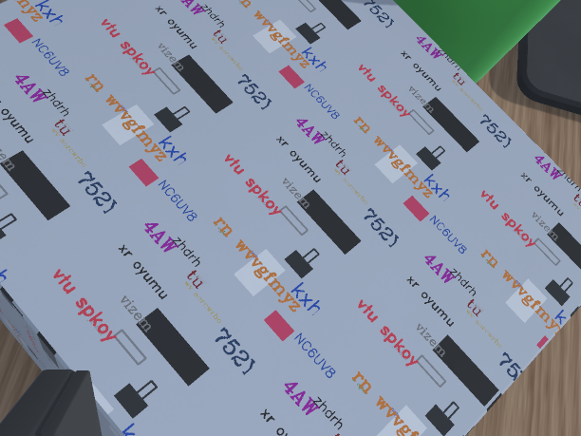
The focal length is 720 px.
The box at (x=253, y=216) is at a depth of 20 centimeters.
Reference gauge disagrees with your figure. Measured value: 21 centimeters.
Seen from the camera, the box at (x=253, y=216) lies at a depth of 21 centimeters.
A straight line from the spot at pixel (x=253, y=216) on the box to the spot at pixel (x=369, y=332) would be 5 centimeters long.
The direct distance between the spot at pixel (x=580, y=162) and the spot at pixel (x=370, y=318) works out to 20 centimeters.
